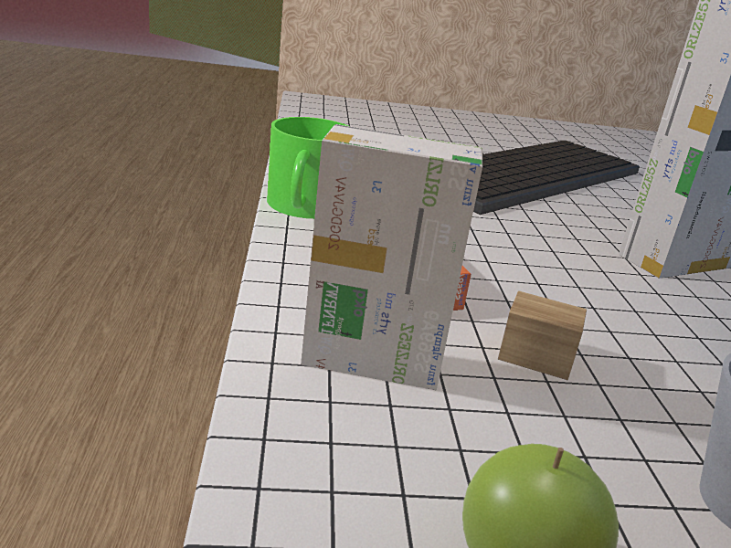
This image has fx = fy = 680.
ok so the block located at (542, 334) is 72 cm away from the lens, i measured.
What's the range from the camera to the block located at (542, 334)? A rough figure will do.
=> 72 cm
